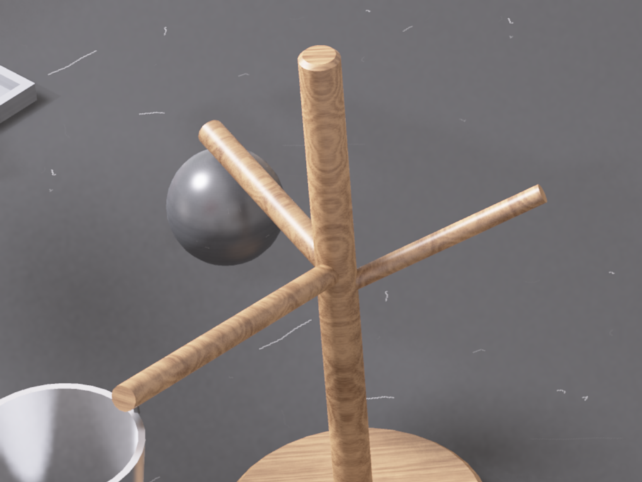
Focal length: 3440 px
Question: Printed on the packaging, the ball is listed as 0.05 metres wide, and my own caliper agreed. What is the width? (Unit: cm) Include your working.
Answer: Physical span = 5.0 cm (given)
So the width is 5.0 cm.
